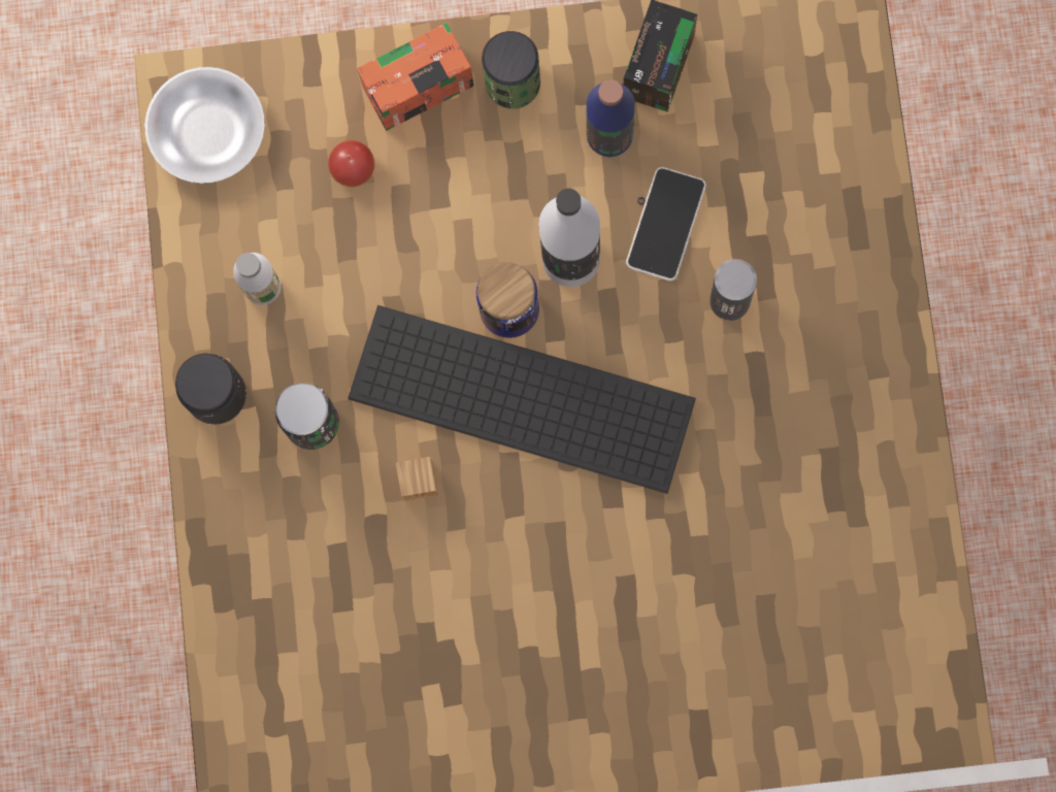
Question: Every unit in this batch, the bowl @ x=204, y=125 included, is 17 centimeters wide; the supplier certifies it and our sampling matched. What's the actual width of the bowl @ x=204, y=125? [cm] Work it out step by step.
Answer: Physical size = 17.0 cm (from the question)
So the width is 17.0 cm.
